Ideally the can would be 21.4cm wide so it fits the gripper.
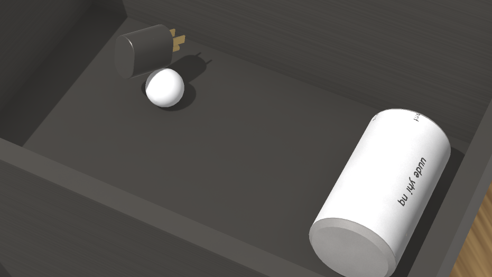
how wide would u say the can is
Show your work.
Distance ≈ 70.5 cm
Edge pixels: (341, 174), (421, 214)
Apparent size = √((421 - 341)² + (214 - 174)²) = 89 px
Focal length ≈ 980 px
Actual size = distance × apparent size / focal length = 70.5 × 89 / 980 = 6.4 cm
